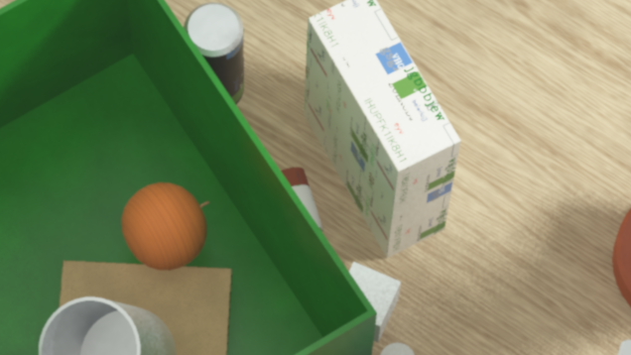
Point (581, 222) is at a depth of 2.45 m.
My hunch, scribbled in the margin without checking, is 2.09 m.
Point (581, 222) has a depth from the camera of 2.45 m.
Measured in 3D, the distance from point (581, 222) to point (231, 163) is 0.33 m.
